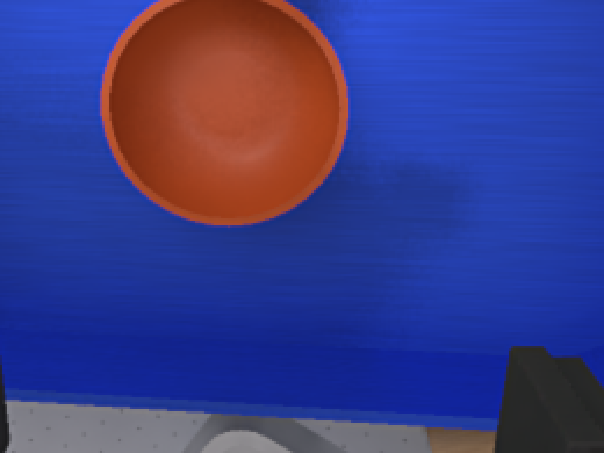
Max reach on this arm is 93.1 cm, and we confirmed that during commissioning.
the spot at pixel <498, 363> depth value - 29.9 cm
